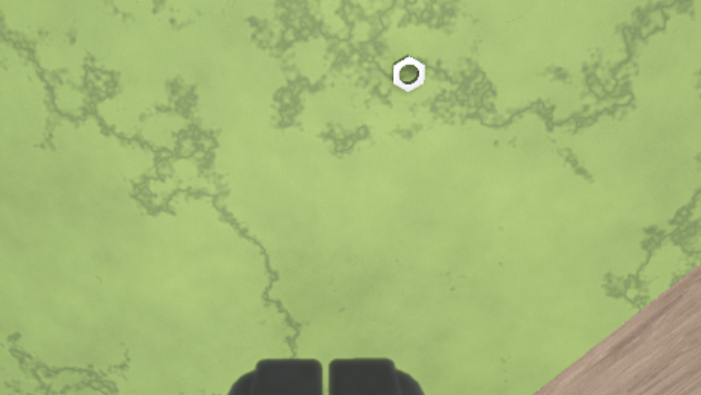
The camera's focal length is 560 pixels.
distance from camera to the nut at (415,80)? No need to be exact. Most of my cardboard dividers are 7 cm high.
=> 30 cm
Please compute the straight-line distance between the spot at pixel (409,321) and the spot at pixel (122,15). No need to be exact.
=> 25 cm
